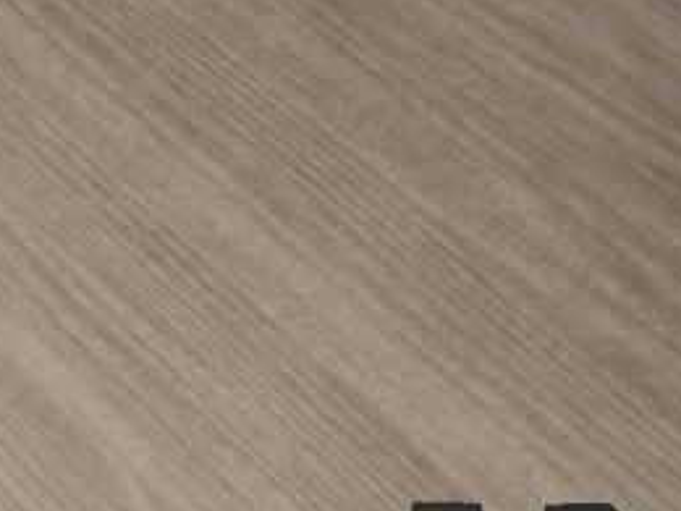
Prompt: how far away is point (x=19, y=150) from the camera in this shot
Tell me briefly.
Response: Approximately 222 millimetres.

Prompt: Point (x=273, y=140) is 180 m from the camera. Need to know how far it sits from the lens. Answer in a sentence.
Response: About 180 millimetres, going by the photo. Is 180 m a typo?

